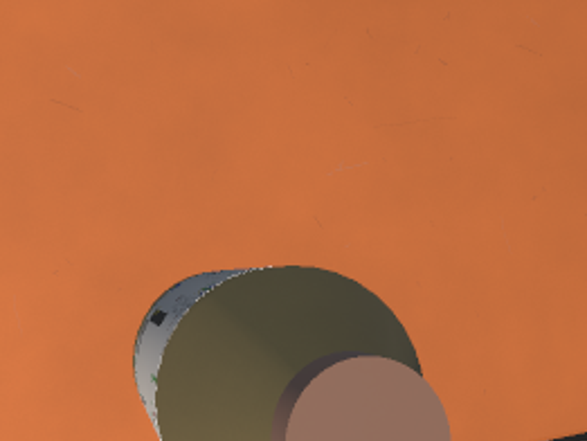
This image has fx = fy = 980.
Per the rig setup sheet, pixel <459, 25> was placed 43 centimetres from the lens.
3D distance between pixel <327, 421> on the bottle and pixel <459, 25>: 28 centimetres
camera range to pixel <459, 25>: 43 centimetres
